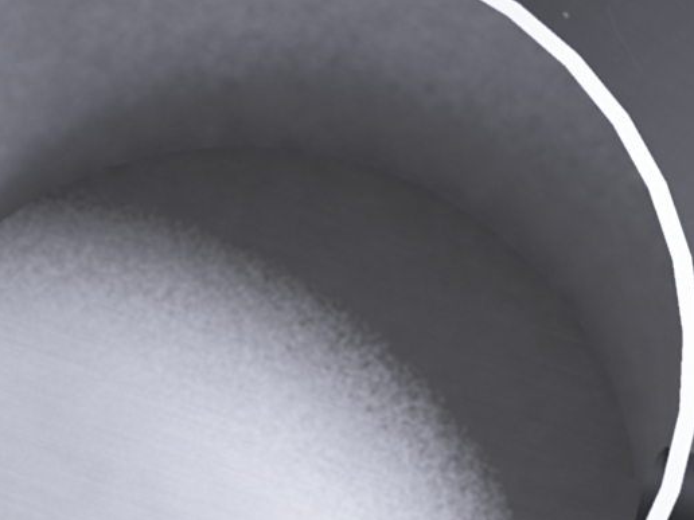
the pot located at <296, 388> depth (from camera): 76 centimetres
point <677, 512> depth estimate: 65.4 centimetres
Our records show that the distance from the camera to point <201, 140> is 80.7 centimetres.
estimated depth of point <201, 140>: 80.7 centimetres
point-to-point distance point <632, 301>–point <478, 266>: 6.2 centimetres
